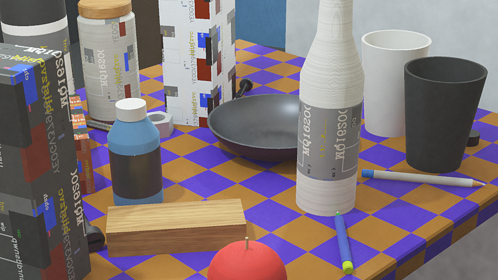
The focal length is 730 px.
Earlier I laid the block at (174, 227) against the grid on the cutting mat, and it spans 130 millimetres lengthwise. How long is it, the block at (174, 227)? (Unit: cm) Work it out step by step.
Real size = 13.0 cm (from the question)
So the length is 13.0 cm.
